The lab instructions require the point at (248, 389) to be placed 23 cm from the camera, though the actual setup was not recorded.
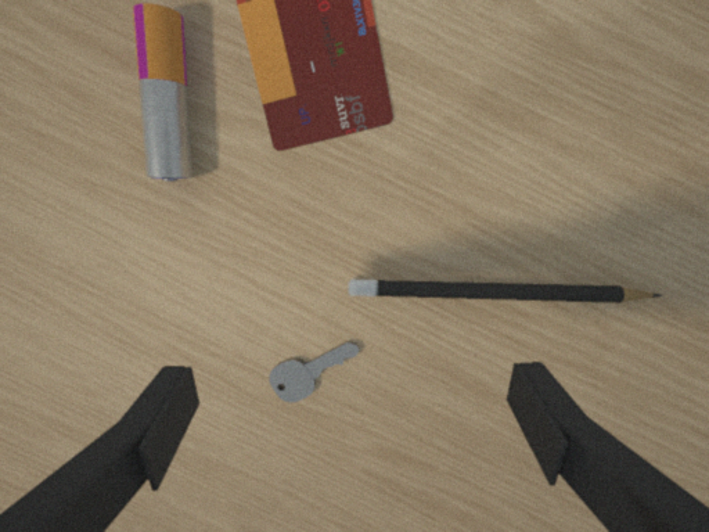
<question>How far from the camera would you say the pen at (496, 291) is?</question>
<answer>~16.6 cm</answer>
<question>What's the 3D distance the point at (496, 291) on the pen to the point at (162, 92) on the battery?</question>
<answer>~16 cm</answer>
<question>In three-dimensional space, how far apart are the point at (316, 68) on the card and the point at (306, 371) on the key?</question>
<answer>~13.7 cm</answer>
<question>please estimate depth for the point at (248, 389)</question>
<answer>~19.8 cm</answer>
